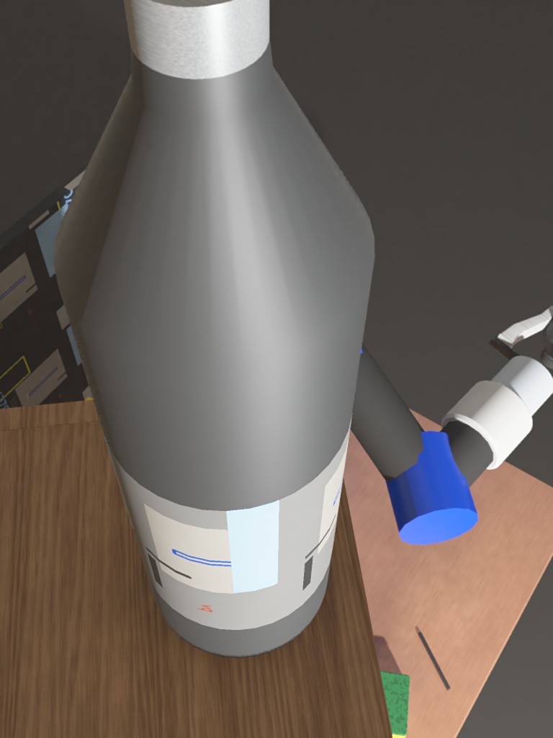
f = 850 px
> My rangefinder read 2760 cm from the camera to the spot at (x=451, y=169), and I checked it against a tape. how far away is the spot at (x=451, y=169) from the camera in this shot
It looks closer to 2760 mm, so I'd double-check that 2760 cm.
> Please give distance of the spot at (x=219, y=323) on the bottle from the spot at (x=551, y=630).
Around 1891 mm
